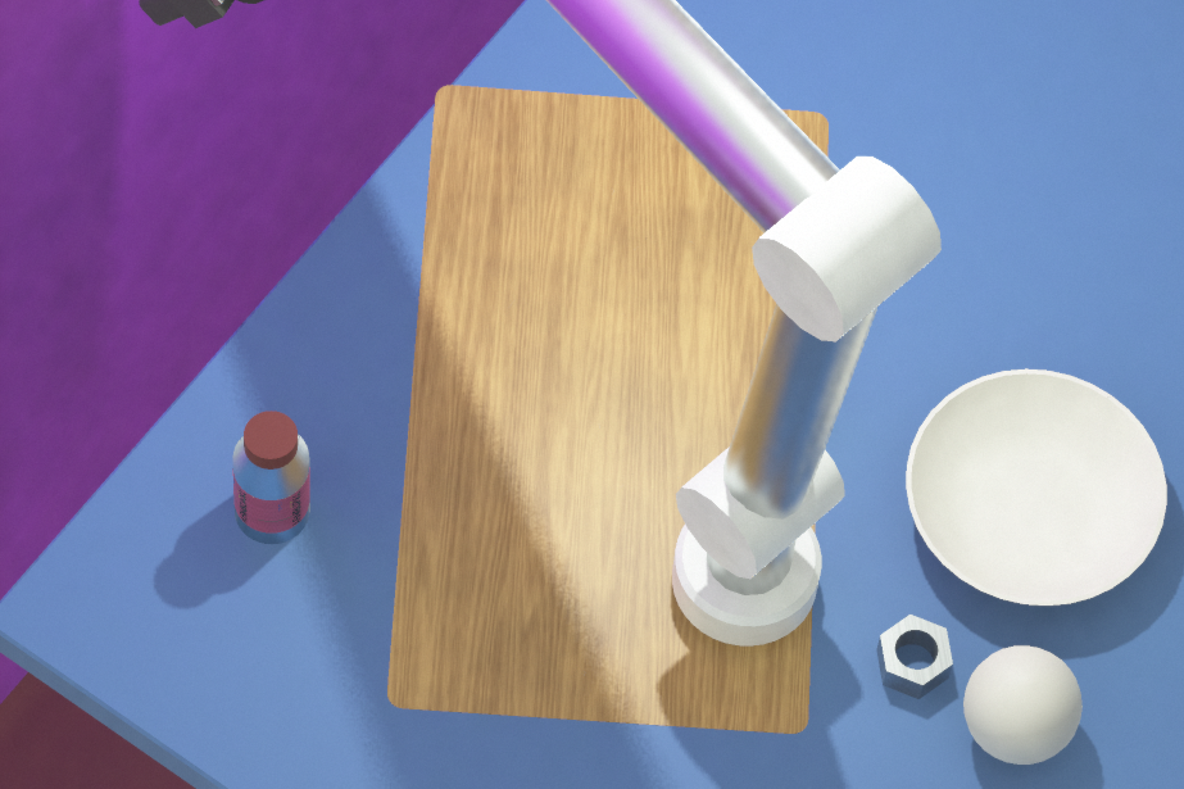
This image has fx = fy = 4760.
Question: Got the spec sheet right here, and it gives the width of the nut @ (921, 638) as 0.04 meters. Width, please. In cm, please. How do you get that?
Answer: Real span ≈ 4.0 cm (as stated)
There's nothing to calculate: the width is 4.0 cm.
